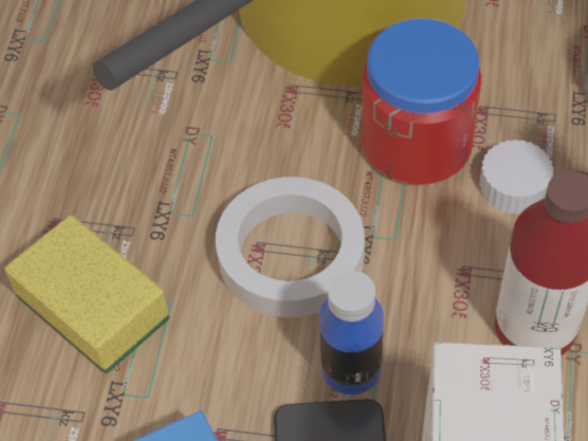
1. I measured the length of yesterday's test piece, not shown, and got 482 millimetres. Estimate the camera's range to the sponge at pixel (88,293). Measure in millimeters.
848 millimetres.
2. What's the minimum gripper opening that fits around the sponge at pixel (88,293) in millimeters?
69 millimetres.
